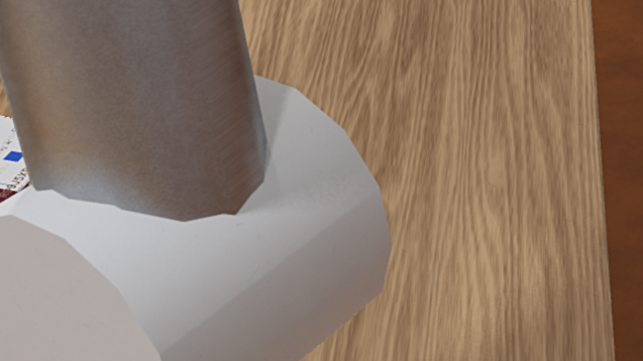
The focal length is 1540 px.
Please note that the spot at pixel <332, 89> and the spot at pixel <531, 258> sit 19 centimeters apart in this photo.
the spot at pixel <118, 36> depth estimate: 40 centimeters
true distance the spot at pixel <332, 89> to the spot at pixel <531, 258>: 19 centimeters
